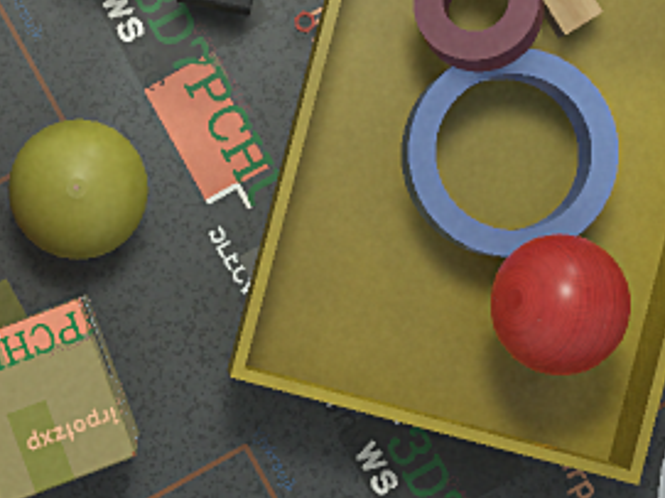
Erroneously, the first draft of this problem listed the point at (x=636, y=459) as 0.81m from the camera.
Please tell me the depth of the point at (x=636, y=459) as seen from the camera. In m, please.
Approx. 1.49m.
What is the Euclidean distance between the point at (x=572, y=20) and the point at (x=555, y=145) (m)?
Approx. 0.07m.
